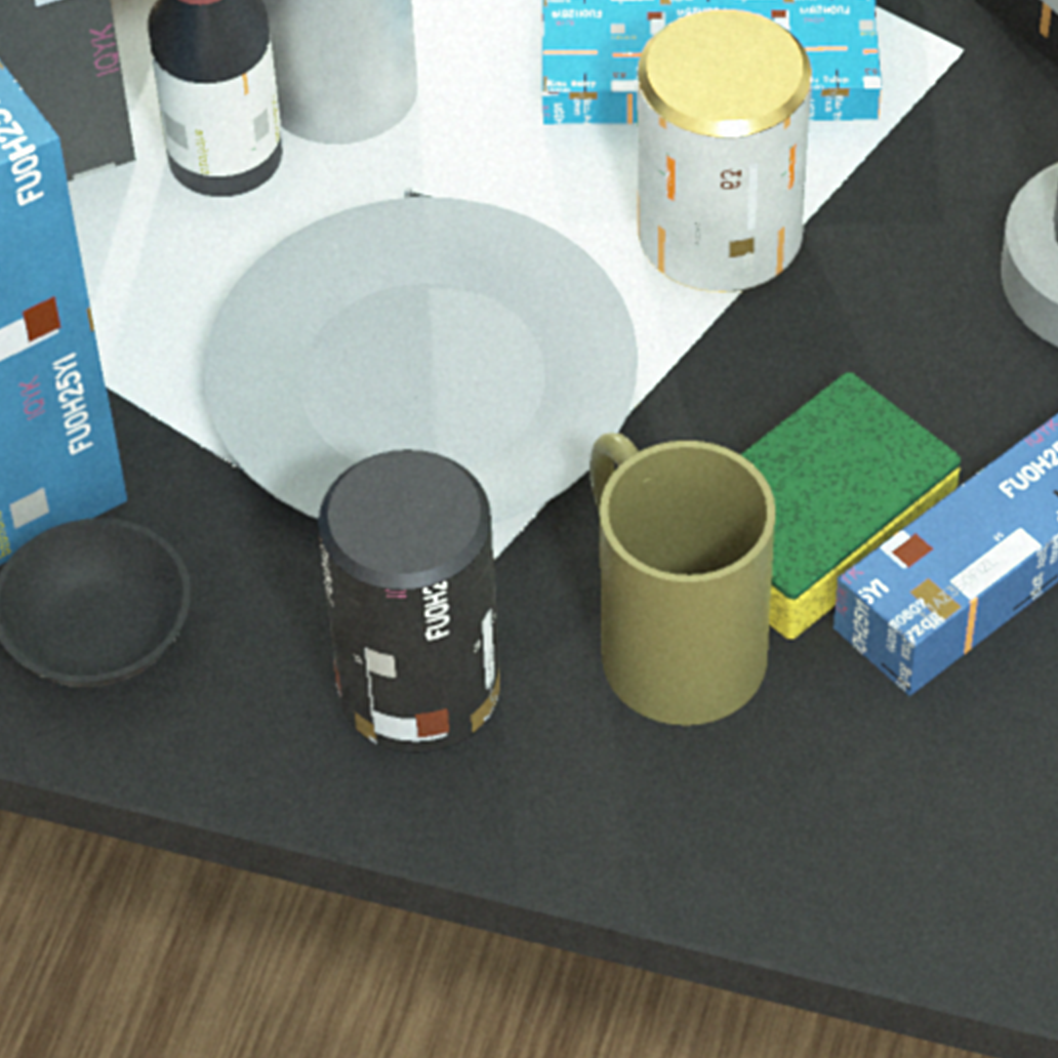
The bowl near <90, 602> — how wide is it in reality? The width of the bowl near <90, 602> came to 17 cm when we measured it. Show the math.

Real size ≈ 17.0 cm, as given
So the width is 17.0 cm.
